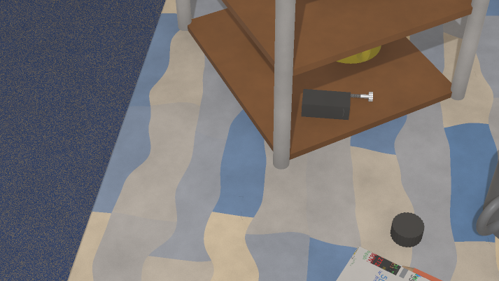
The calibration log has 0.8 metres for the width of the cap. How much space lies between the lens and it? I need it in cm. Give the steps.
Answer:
0.8 metres can't be right, so I'll go by the picture.
True size ≈ 3.3 cm
Endpoints: (391, 226), (423, 232)
Apparent size = √((423 − 391)² + (232 − 226)²) = 33 px
Focal length ≈ 780 px
Depth = focal length × true size / apparent size = 780 × 3.3 / 33 = 78.0 cm
